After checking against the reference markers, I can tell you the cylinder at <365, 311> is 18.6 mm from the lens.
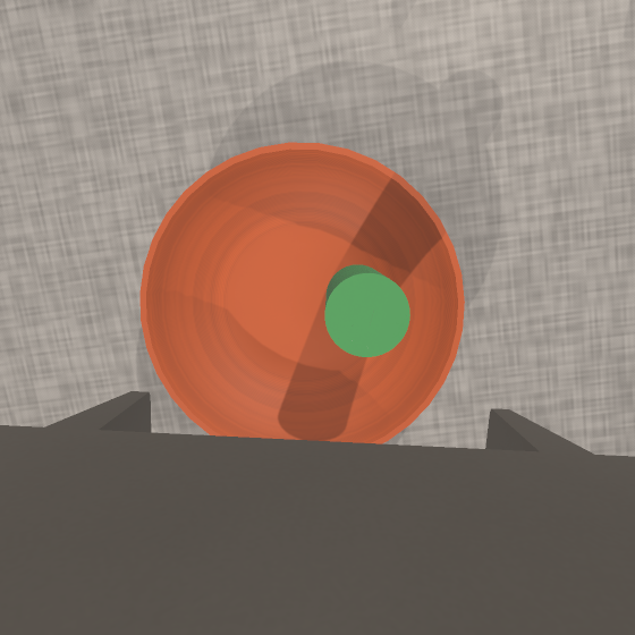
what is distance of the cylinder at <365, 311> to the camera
I think there's been a mix-up: it looks like 18.6 cm, not 18.6 mm.
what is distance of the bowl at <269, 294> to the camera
25.7 cm.
